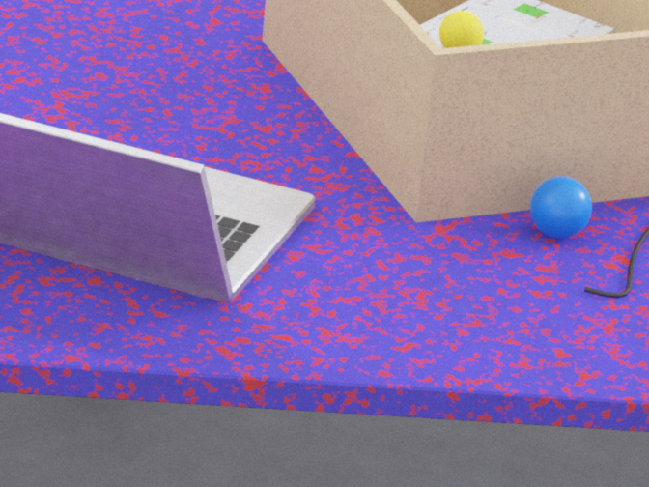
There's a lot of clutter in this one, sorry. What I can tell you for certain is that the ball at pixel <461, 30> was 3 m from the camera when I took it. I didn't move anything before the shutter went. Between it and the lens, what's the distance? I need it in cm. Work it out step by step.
Depth ≈ 300.0 cm (from the question)
There's nothing to calculate: the depth is 300.0 cm.
